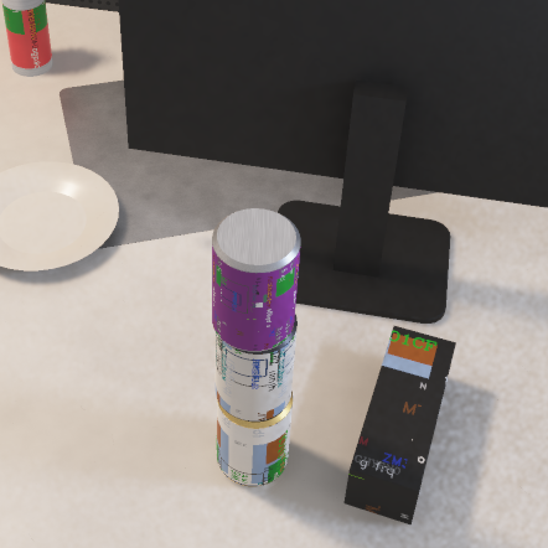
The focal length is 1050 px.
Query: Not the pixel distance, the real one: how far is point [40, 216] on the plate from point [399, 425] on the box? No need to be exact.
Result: About 55 cm.
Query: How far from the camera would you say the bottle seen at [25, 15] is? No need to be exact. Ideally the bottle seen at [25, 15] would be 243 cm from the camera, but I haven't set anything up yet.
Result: About 146 cm.
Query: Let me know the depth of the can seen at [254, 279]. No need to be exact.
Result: About 86 cm.
